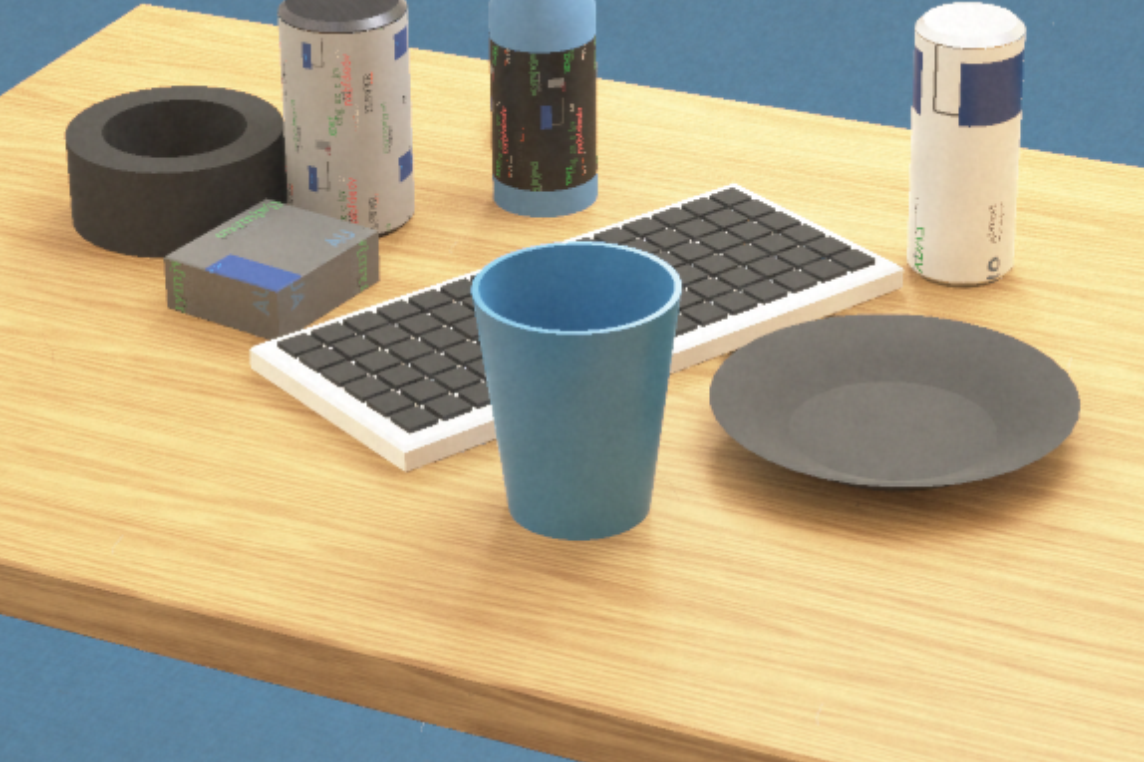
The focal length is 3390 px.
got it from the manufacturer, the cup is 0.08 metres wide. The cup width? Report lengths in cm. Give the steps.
Actual span = 8.0 cm (as stated)
No estimate is needed, so the answer is 8.0 cm.
